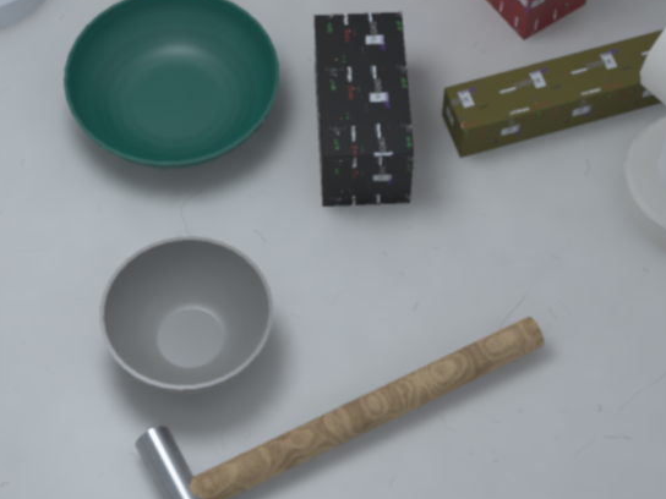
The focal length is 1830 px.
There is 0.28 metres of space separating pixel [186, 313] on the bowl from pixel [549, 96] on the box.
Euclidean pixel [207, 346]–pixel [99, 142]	0.15 metres
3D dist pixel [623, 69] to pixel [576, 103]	0.04 metres
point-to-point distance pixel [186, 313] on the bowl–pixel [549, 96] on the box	0.28 metres
